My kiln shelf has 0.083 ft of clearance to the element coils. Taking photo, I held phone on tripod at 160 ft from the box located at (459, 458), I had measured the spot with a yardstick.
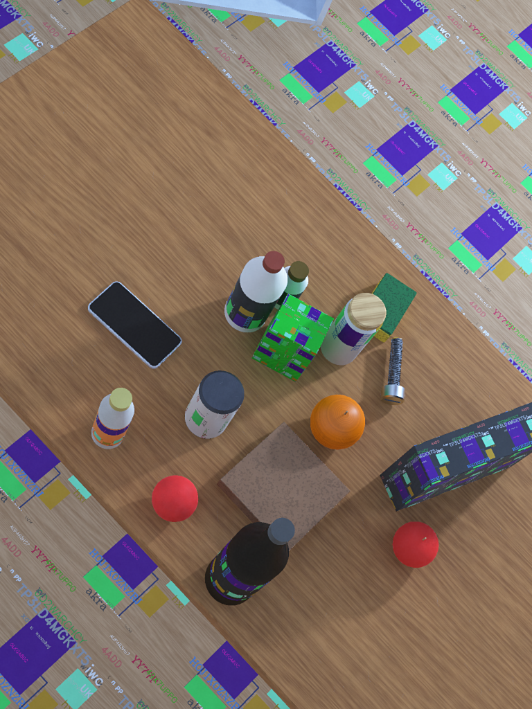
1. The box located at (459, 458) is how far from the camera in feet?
I think there's been a mix-up: it looks like 5.6 ft, not 160 ft.
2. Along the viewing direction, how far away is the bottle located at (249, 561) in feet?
5 ft
